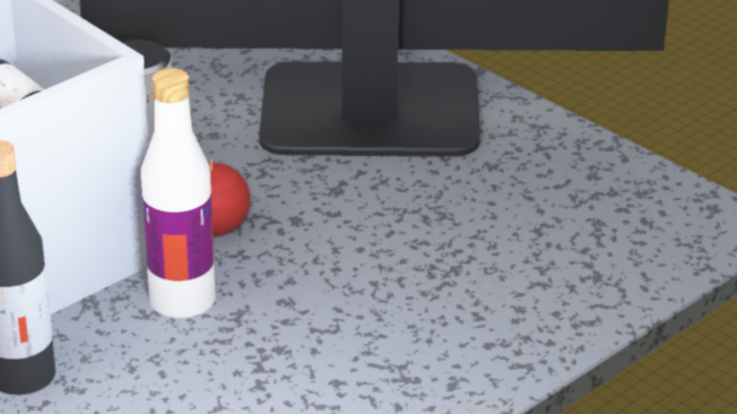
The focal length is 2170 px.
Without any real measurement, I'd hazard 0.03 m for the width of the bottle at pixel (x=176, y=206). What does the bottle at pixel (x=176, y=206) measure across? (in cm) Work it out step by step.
Distance from the camera ≈ 188.2 cm
Edge pixels: (142, 195), (211, 191)
Size in pixels = √((211 − 142)² + (195 − 191)²) = 69 px
Physical size = distance from the camera × size in pixels ÷ focal length = 188.2 × 69 ÷ 2170 = 6.0 cm
